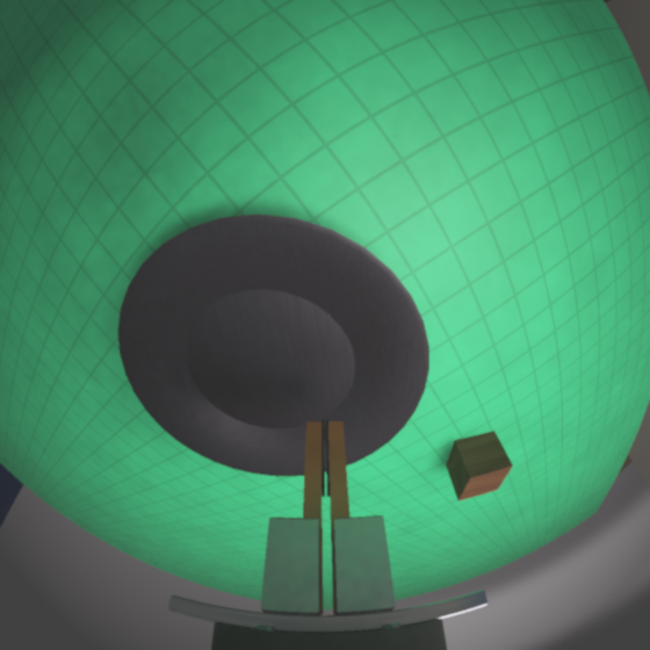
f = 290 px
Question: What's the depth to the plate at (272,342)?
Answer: ~147 mm

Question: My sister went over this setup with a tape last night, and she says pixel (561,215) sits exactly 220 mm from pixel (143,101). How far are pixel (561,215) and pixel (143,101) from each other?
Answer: 220 mm

